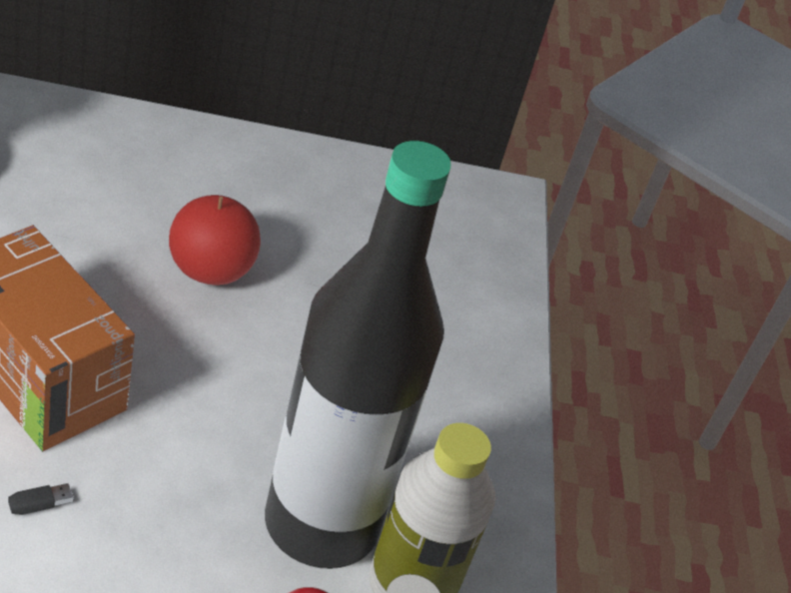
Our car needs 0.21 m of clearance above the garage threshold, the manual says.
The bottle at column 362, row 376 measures 0.07 m across.
